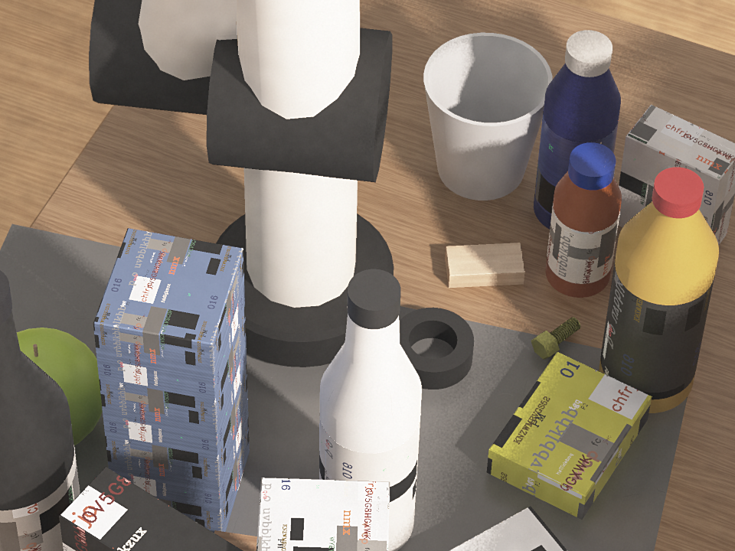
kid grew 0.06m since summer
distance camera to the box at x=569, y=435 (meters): 1.59
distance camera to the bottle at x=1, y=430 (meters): 1.36
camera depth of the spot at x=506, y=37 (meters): 1.73
